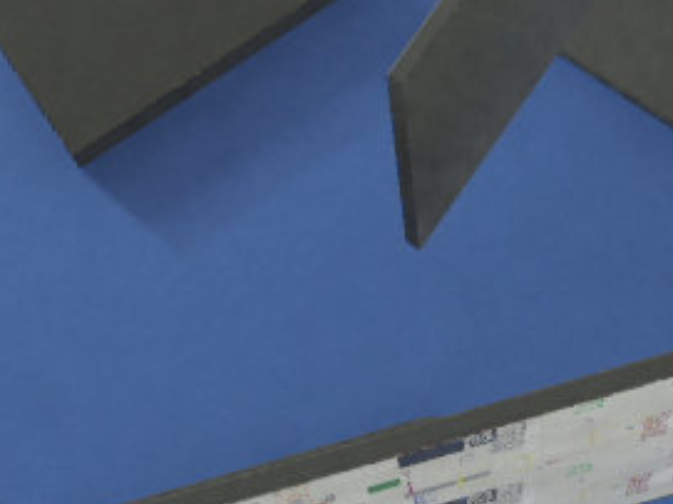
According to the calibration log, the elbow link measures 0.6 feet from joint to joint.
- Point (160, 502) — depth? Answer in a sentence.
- The distance between the lens and point (160, 502) is 4.2 feet.
